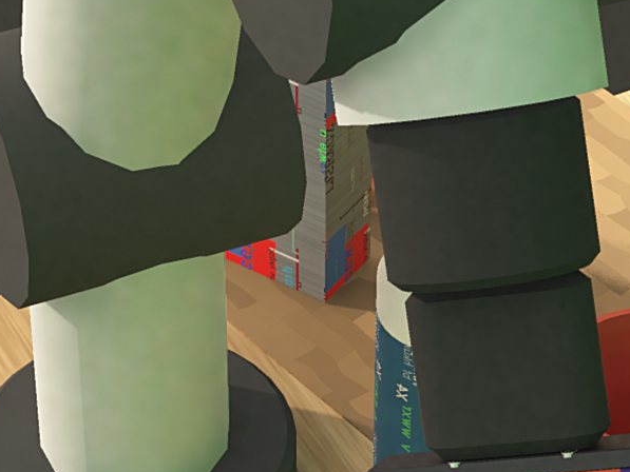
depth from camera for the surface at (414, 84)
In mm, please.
839 millimetres
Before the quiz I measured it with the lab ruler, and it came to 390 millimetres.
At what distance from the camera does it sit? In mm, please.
390 millimetres
